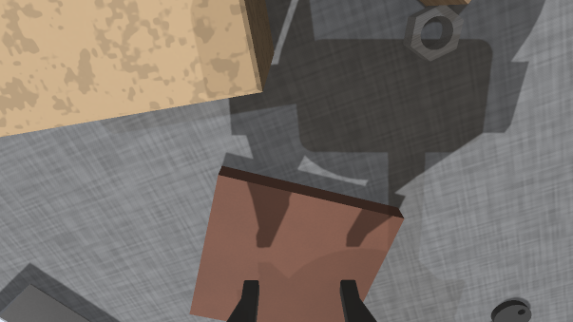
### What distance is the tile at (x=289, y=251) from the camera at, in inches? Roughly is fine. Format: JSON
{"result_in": 6}

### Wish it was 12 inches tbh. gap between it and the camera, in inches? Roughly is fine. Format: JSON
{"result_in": 6}

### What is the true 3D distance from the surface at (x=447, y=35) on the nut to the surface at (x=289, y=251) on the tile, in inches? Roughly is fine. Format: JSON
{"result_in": 4}

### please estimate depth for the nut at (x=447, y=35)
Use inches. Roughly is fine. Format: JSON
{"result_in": 5}

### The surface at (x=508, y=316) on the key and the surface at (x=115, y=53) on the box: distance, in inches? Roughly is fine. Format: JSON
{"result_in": 8}

